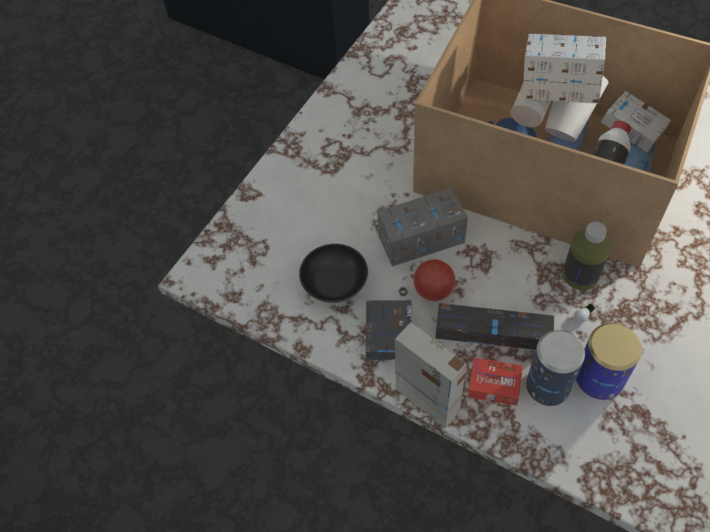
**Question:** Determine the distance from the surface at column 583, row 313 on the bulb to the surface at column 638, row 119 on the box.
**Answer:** Somewhere around 0.355 m.

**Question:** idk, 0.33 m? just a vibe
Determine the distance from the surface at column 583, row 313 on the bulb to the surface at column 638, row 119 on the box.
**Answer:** 0.355 m or so.

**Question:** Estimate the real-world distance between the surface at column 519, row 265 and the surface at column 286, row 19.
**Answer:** Looks like 1.535 m.

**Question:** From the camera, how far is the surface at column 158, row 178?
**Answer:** 2.528 m.

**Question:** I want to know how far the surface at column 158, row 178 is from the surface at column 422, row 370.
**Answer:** They're about 1.63 m apart.

